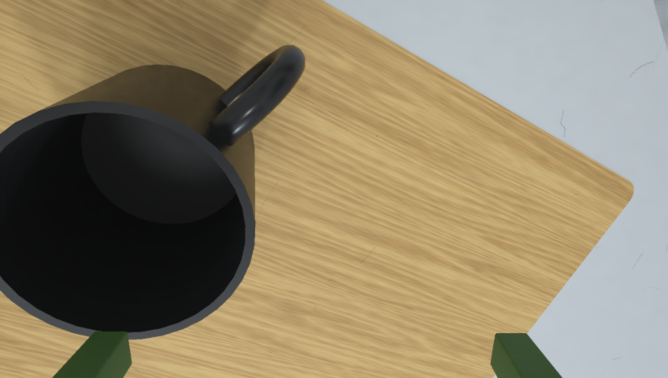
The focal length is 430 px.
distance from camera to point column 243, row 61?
Approximately 190 mm
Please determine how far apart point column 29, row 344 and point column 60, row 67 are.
Approximately 150 mm
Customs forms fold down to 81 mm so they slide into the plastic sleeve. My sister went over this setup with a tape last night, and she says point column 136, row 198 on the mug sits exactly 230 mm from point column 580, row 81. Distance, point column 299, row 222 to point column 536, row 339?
Approximately 189 mm
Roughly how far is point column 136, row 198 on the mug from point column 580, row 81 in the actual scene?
230 mm
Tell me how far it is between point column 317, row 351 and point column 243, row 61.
Approximately 174 mm
